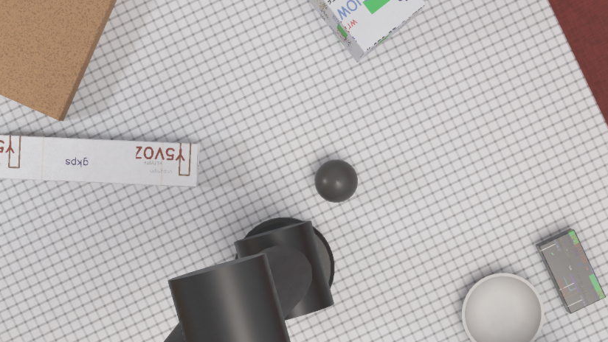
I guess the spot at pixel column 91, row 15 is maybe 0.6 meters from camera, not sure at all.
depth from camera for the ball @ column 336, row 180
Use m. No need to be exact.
2
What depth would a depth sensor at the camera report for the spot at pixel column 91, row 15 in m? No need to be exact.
2
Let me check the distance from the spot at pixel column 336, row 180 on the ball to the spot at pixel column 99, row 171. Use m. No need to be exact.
0.2
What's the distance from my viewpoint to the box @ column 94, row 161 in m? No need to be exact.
2
